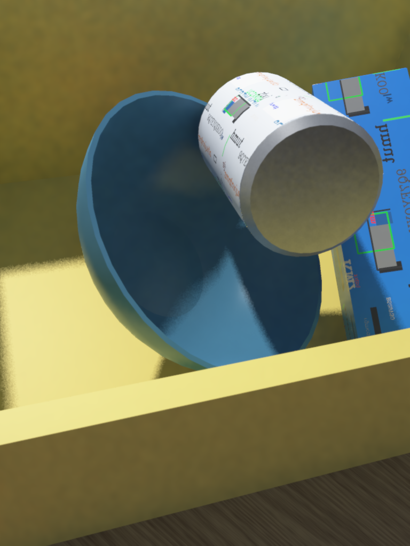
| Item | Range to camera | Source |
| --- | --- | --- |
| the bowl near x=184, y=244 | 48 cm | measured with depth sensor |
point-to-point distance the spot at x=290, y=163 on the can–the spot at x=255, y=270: 16.1 cm
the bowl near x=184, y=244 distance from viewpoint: 48 cm
